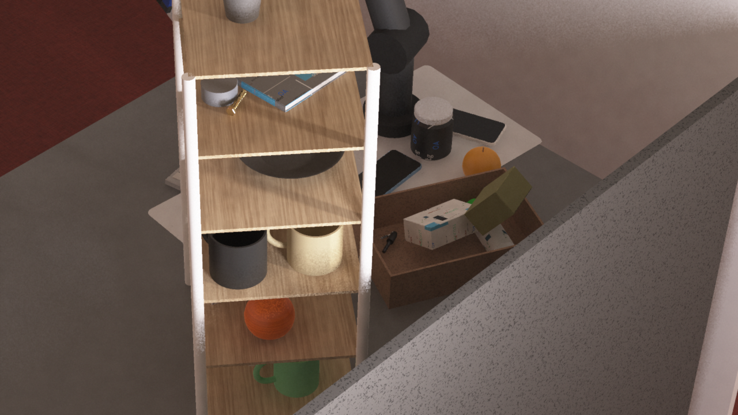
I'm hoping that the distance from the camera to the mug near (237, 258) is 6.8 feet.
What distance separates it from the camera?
The mug near (237, 258) sits 8.7 feet from the camera.
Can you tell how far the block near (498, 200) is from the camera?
The camera is separated from the block near (498, 200) by 10.1 feet.
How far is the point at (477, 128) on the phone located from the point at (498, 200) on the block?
Between the point at (477, 128) on the phone and the point at (498, 200) on the block, the distance is 1.3 feet.
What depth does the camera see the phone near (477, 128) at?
The camera is separated from the phone near (477, 128) by 11.3 feet.
